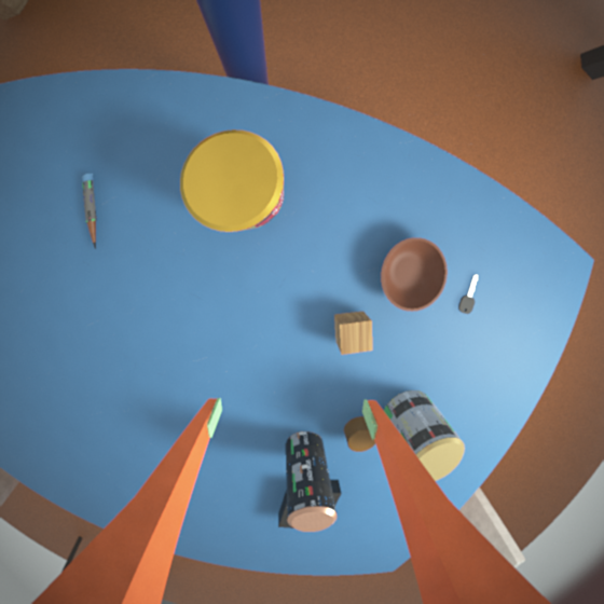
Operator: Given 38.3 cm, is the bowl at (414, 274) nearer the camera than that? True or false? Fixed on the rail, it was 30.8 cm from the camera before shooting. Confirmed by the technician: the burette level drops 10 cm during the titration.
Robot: true
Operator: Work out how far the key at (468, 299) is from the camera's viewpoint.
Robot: 32.2 cm
